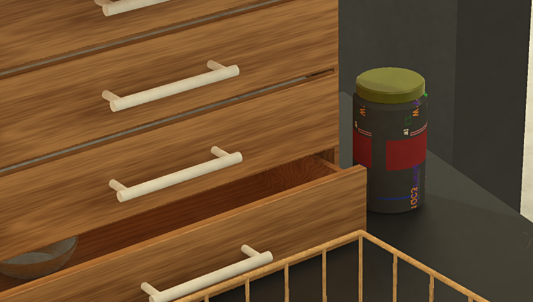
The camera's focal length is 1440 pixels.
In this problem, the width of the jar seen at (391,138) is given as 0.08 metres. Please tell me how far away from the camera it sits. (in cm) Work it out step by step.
Actual size ≈ 8.0 cm (given)
Edge pixels: (352, 141), (426, 141)
Apparent size = 426 - 352 = 74 px
Distance from the camera = focal length × actual size / apparent size = 1440 × 8.0 / 74 = 155.7 cm
